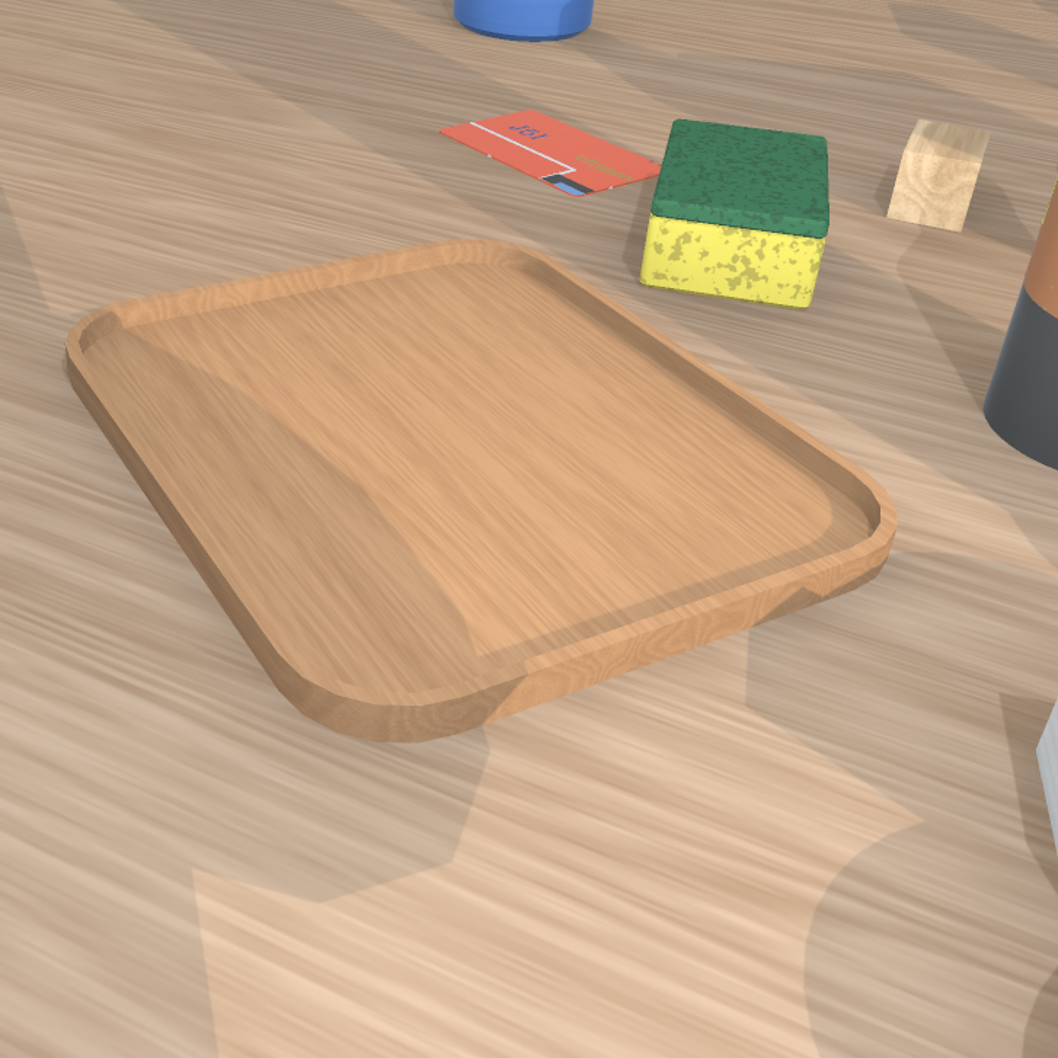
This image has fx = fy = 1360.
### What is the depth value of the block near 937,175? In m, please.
0.5

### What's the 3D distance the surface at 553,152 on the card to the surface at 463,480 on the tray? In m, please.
0.255

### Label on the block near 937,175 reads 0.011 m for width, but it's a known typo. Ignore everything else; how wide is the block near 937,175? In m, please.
0.026

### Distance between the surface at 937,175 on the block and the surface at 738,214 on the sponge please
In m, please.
0.117

